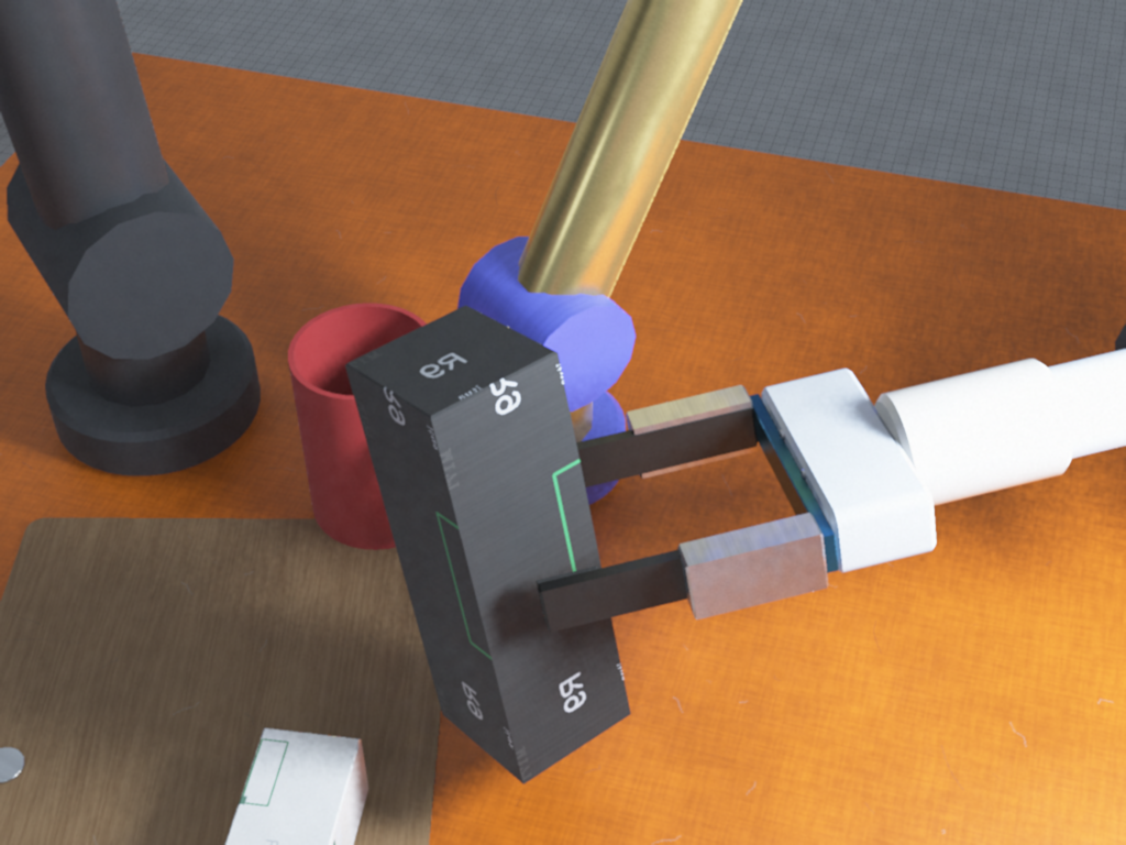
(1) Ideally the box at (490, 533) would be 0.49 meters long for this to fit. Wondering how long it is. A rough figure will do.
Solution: Roughly 0.21 meters.
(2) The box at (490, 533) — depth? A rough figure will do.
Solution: Roughly 0.7 meters.
